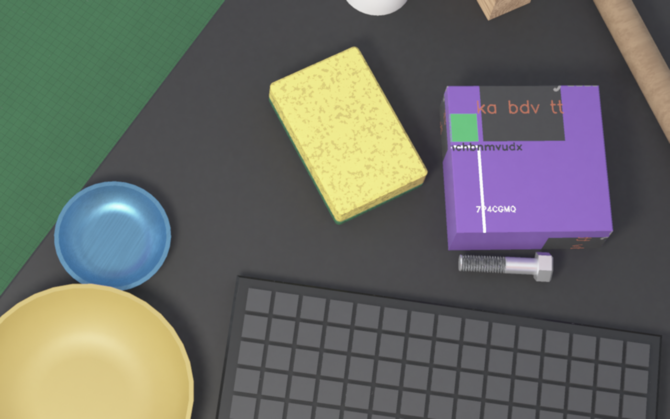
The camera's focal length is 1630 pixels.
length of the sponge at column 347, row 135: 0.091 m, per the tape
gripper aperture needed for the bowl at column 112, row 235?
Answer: 0.064 m
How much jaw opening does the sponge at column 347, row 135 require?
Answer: 0.06 m
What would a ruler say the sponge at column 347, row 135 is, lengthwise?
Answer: 0.091 m
